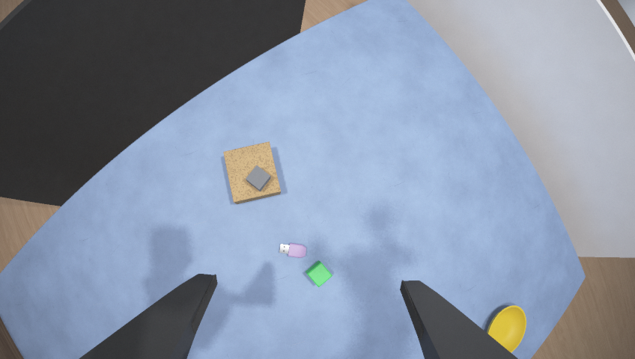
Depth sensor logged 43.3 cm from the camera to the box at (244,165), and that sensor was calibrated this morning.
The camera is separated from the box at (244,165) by 43.3 cm.
